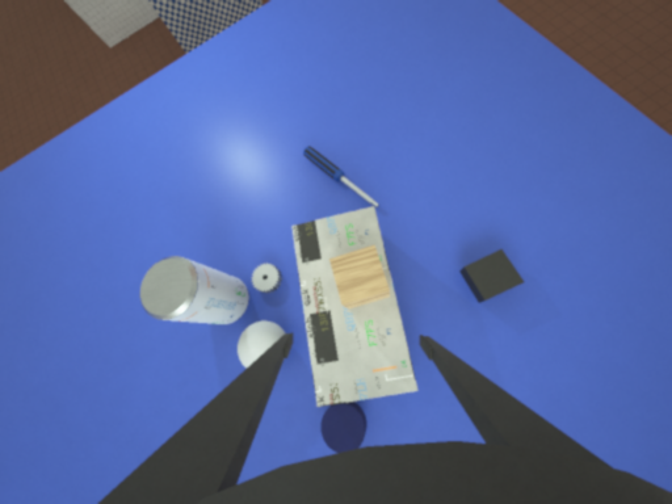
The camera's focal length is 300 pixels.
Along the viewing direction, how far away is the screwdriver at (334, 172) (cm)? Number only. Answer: 42.2
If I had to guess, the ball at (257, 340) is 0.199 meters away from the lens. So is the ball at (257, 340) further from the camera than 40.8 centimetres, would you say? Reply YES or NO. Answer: NO.
